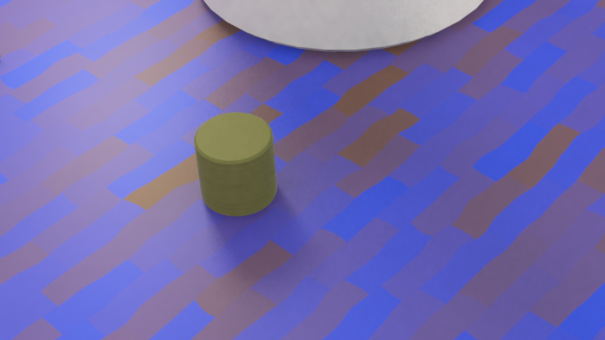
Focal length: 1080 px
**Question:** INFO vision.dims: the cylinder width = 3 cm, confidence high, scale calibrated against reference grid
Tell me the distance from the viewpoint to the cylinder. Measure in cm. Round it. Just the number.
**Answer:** 41

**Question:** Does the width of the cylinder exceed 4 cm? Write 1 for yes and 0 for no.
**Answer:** 0

